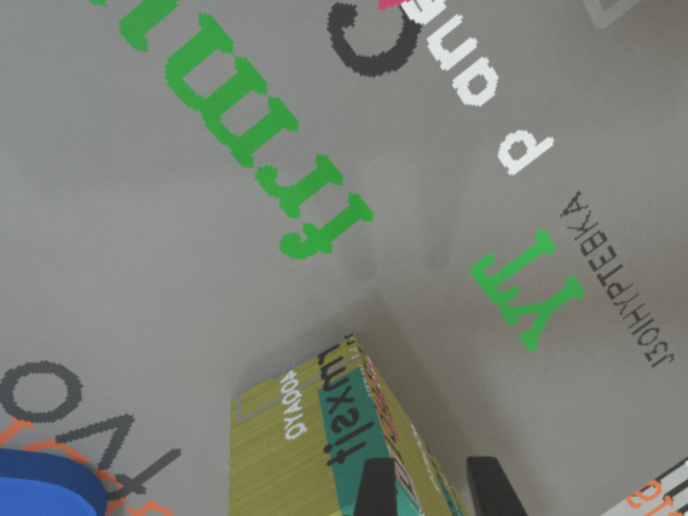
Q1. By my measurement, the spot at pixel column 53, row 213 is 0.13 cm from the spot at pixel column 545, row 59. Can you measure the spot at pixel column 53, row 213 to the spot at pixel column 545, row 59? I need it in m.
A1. Roughly 0.129 m. The 0.13 cm figure must have the wrong number or unit.

